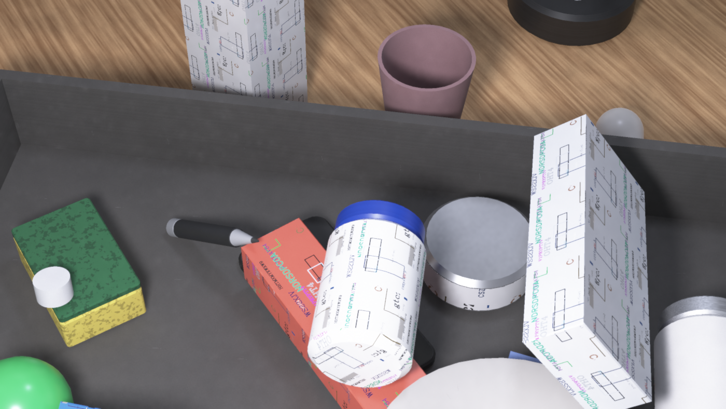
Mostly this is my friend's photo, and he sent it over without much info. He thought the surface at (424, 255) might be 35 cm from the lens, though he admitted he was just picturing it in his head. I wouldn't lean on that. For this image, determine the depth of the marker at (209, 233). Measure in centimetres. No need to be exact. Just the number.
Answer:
86
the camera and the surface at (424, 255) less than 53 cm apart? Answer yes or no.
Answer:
no
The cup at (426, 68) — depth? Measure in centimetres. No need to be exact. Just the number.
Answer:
96
